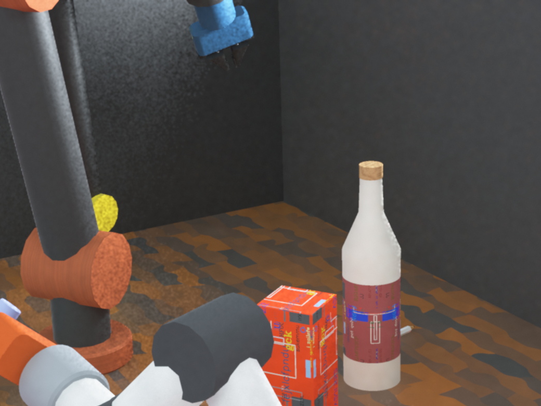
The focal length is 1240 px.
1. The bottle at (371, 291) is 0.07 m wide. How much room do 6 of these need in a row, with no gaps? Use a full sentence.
It works out to 0.42 m.
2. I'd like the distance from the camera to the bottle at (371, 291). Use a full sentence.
The scene depth at the bottle at (371, 291) is 1.5 m.
